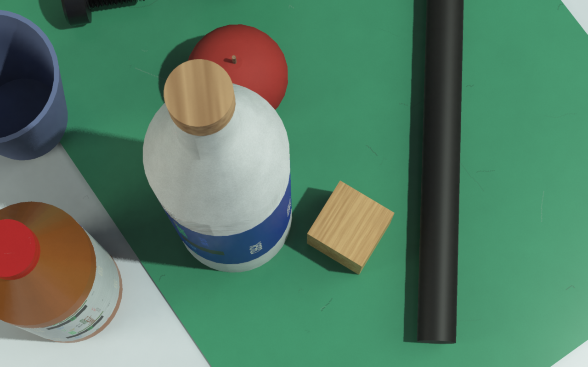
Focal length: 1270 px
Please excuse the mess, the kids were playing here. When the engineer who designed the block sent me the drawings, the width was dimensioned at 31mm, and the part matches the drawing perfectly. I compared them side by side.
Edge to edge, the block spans 31mm.
